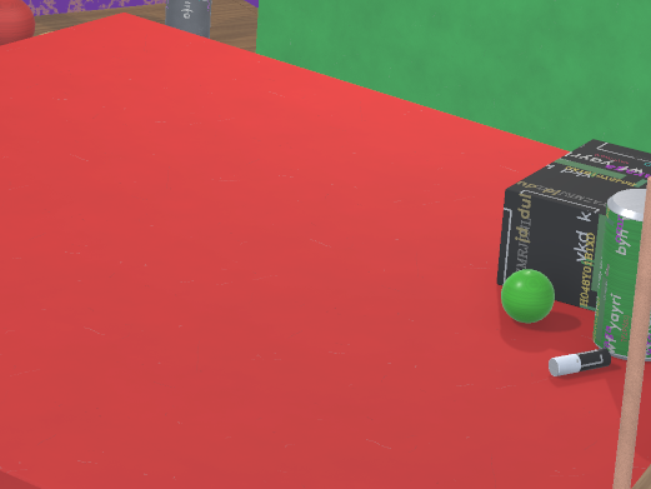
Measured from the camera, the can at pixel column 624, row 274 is 2.2 m away.
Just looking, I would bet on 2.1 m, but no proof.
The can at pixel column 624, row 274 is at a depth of 2.2 m.
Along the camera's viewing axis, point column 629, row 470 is 2 m out.
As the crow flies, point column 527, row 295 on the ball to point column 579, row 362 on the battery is 0.1 m.
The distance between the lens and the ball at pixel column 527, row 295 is 2.3 m.
